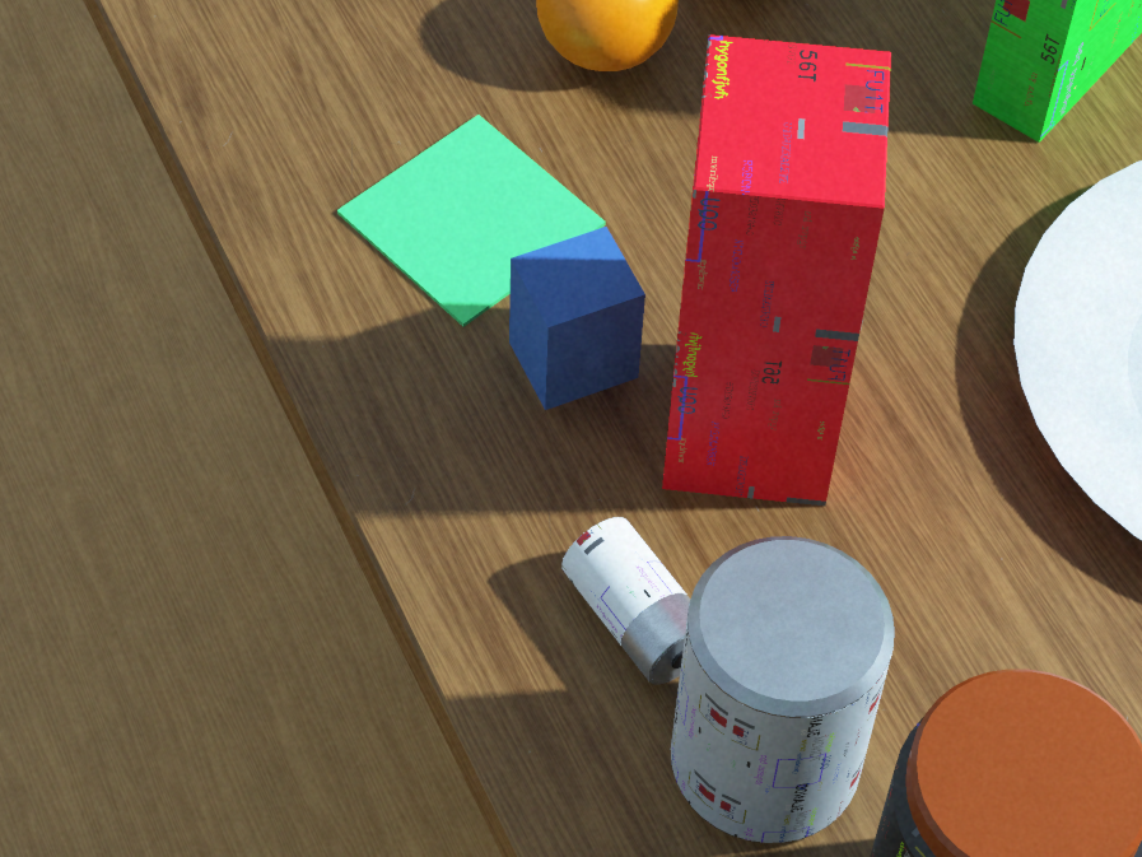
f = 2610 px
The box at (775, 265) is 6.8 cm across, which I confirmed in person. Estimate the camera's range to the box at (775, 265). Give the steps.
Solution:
Actual size ≈ 6.8 cm (given)
Opposite edges: (685, 261), (868, 280)
Size in the image = √((868 - 685)² + (280 - 261)²) = 184 px
Distance from the camera = focal length · actual size / size in the image = 2610 · 6.8 / 184 = 96.5 cm
